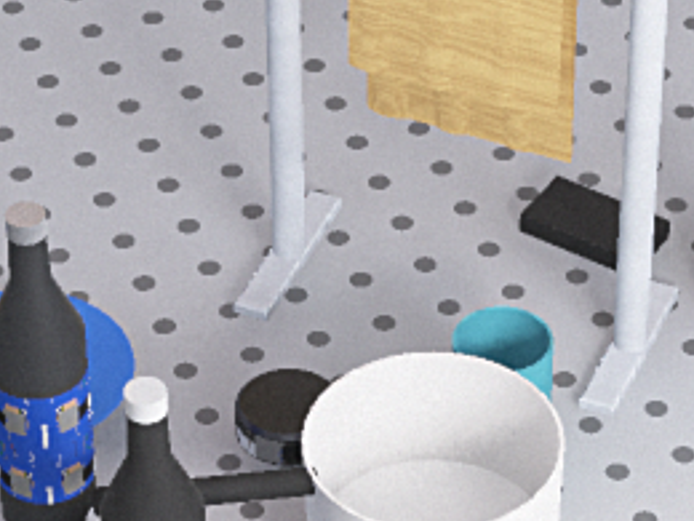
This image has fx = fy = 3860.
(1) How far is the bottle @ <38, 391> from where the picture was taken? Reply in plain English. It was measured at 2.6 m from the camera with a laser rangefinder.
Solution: 2.6 m.
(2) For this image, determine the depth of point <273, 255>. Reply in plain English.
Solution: It's 2.9 m away.
